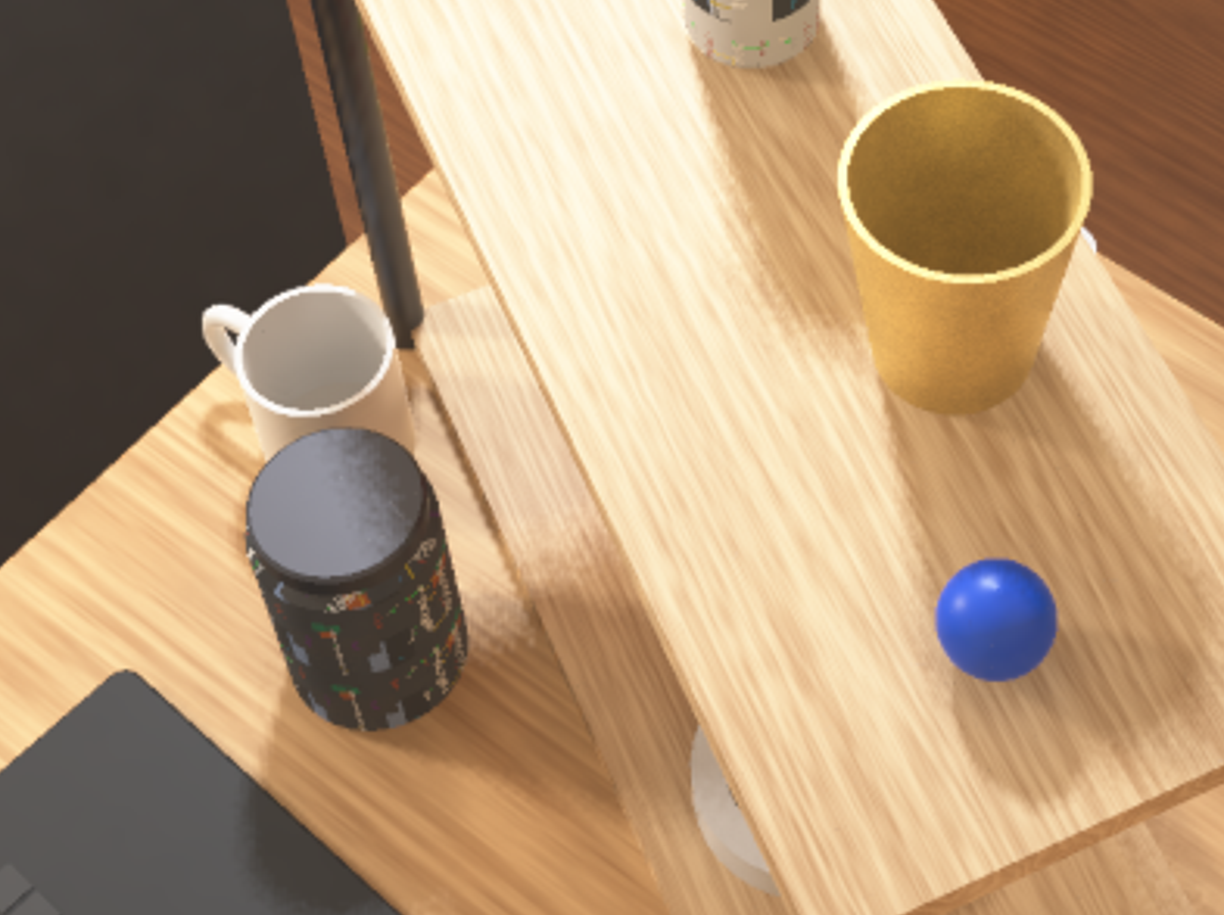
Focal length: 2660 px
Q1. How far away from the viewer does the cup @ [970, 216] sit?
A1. I'd say 94.1 cm.

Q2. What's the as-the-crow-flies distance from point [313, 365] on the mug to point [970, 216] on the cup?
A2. Roughly 48.1 cm in a straight line.

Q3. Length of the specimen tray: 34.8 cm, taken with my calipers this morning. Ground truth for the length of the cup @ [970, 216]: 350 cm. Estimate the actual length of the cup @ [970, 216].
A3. About 11.4 cm, going by the photo. Is 350 cm a typo?

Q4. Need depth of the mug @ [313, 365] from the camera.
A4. The camera is 129.5 cm from the mug @ [313, 365].

